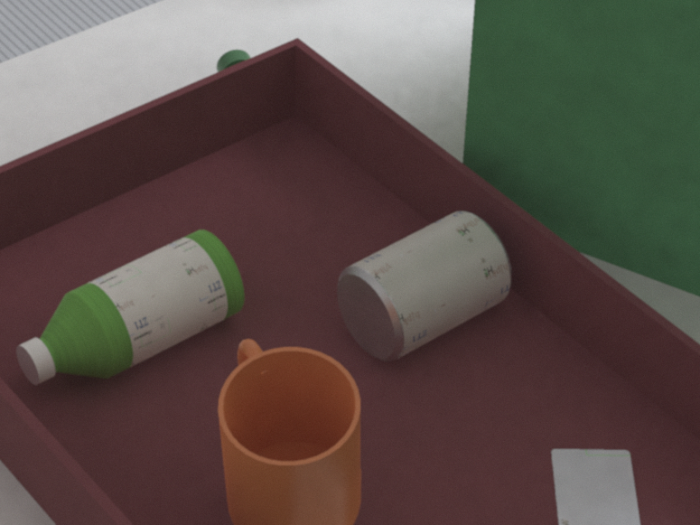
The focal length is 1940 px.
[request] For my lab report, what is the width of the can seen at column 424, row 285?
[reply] around 7 cm
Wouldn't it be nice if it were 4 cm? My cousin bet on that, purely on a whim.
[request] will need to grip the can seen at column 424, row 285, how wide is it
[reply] around 7 cm
